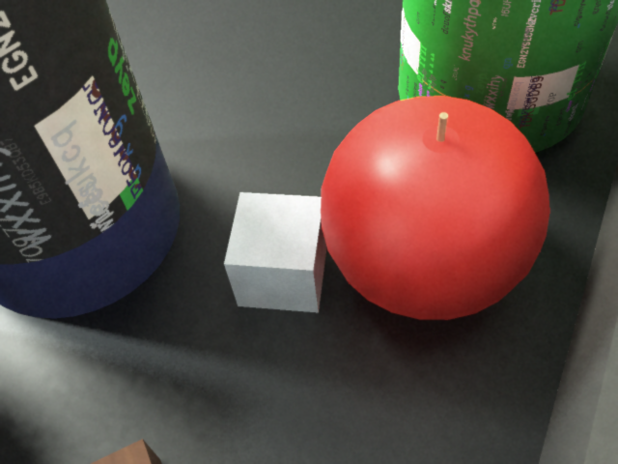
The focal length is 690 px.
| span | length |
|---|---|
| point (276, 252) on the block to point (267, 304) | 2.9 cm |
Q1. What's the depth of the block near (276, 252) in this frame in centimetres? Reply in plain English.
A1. 23.8 cm from the camera.

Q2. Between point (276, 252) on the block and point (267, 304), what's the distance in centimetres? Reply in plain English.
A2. Straight line: 2.9 cm.

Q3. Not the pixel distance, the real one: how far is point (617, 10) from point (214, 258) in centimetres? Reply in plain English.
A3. Straight line: 17.3 cm.

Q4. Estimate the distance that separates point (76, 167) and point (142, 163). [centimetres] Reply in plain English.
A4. I get 3.3 cm.

